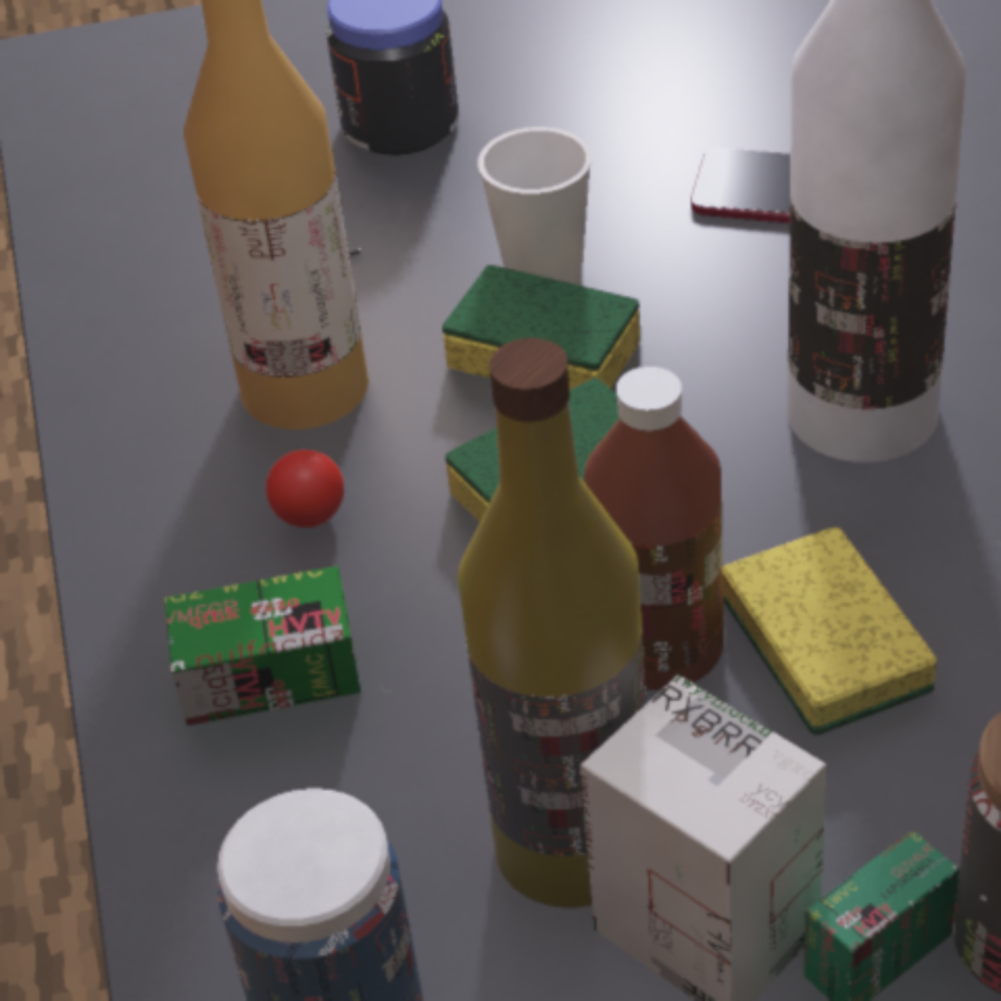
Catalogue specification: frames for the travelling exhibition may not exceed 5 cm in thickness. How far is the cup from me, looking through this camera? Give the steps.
Real size ≈ 6.0 cm
Edge pixels: (488, 200), (588, 208)
Size in the image = √((588 - 488)² + (208 - 200)²) = 100 px
Focal length ≈ 2160 px
Distance from the camera = focal length · real size / size in the image = 2160 · 6.0 / 100 = 129.6 cm
